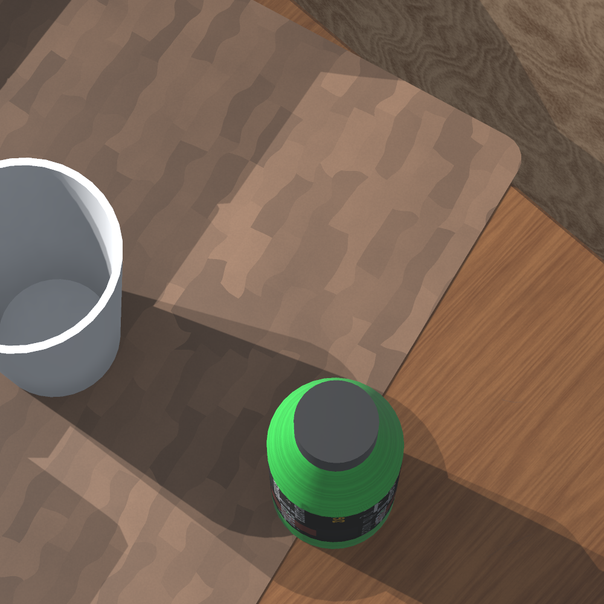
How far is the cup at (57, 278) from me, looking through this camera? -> The cup at (57, 278) sits about 28.7 in away.
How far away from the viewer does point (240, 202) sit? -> 29.3 in.
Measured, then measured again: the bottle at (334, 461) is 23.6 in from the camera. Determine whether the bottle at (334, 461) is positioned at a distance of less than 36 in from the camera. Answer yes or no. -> yes
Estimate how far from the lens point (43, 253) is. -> 27.9 in from the camera.
